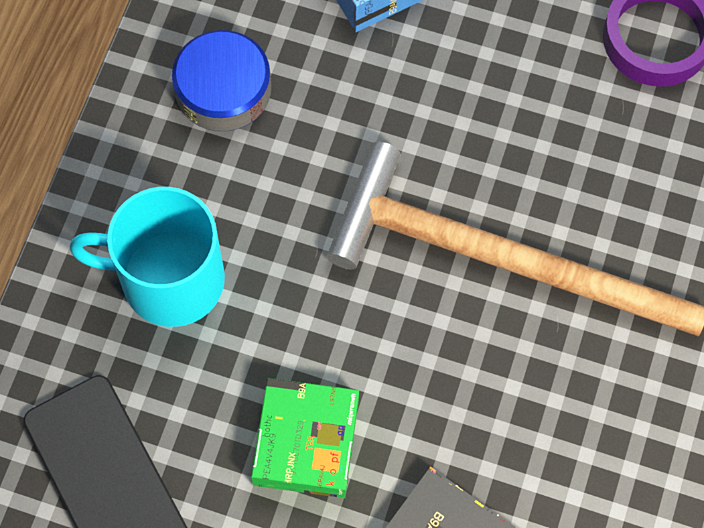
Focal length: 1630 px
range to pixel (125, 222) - 1.32 meters
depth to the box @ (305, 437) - 1.29 meters
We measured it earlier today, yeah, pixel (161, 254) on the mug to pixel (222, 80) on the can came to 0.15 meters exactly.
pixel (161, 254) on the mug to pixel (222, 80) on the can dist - 0.15 meters
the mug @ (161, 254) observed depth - 1.3 meters
